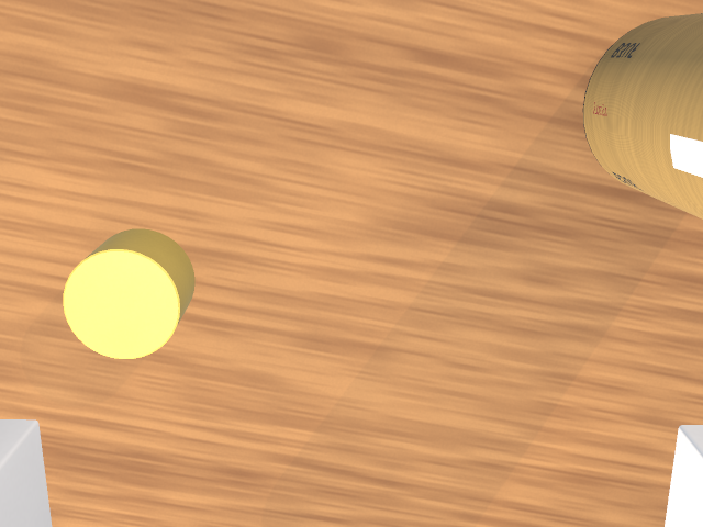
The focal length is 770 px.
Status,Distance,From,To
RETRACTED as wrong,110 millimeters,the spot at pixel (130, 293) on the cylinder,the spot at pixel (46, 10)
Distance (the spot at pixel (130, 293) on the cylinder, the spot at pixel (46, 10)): 88 millimeters
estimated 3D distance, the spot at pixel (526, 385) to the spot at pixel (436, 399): 31 millimeters
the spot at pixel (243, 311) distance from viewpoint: 255 millimeters
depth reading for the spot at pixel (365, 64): 235 millimeters
